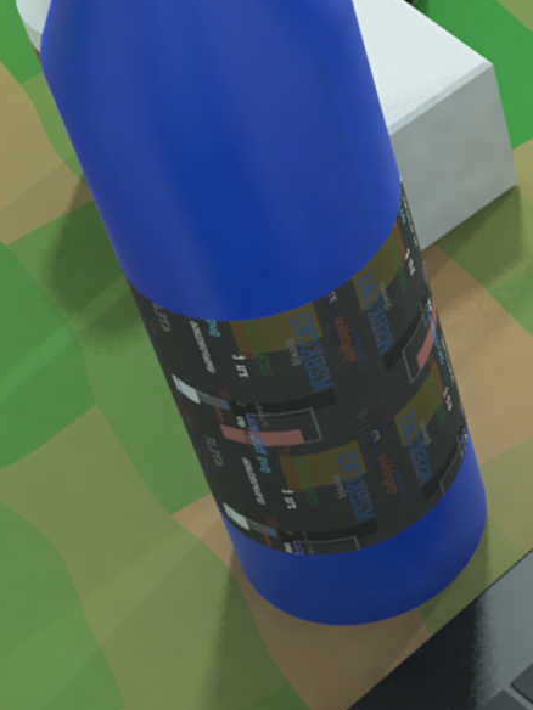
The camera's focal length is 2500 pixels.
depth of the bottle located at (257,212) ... 68.8 centimetres
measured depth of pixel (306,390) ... 74.4 centimetres
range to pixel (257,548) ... 81.8 centimetres
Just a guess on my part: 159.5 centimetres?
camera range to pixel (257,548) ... 81.8 centimetres
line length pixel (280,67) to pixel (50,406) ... 29.5 centimetres
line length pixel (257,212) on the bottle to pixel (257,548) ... 16.6 centimetres
